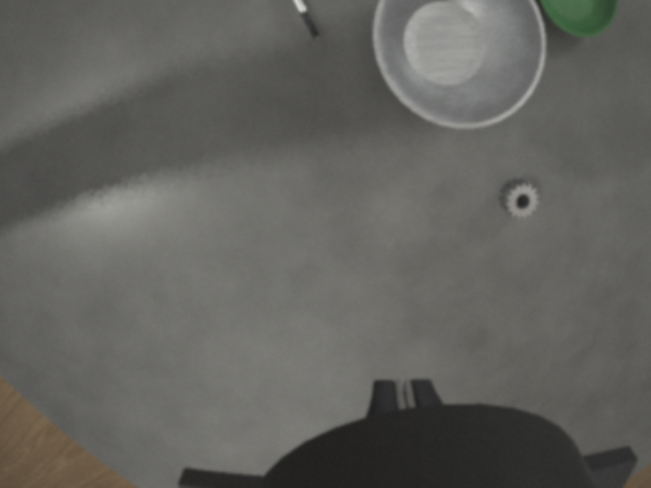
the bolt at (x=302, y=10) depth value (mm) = 259
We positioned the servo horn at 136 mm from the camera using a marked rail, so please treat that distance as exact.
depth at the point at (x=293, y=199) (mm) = 318
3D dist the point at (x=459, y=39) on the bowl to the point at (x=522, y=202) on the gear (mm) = 136
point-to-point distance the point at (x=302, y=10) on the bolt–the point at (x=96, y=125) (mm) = 179
